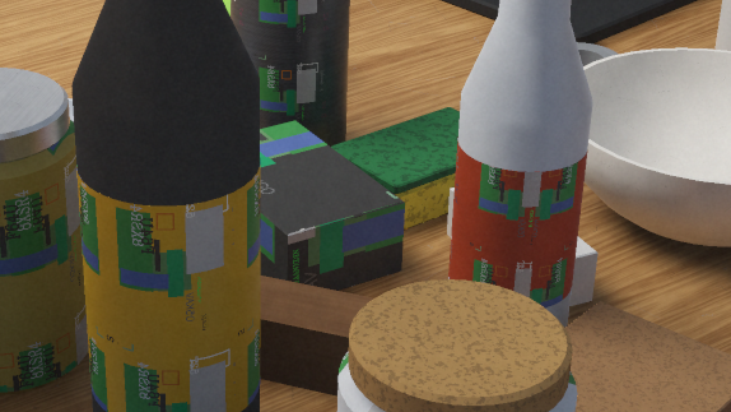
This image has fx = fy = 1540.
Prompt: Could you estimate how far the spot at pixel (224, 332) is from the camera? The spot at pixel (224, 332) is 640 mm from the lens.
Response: 640 mm

